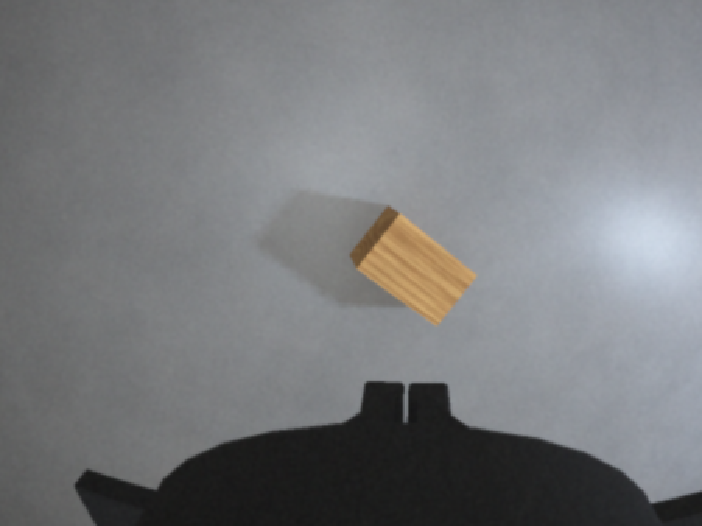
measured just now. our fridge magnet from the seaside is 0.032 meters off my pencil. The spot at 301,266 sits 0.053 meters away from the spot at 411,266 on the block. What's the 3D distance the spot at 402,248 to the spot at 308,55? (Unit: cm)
9.6 cm
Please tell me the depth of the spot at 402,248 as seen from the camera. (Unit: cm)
18.7 cm
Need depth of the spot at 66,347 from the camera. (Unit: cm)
20.5 cm
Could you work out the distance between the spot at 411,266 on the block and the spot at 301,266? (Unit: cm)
5.3 cm
